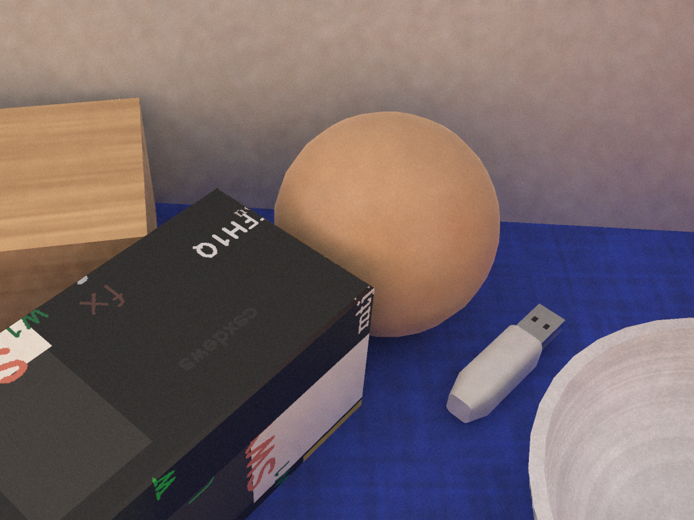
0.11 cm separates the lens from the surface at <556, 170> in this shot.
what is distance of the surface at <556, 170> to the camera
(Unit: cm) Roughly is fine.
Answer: That 0.11 cm doesn't fit this picture. I'd estimate 24 cm.
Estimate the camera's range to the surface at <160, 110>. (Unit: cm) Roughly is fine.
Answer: roughly 23 cm
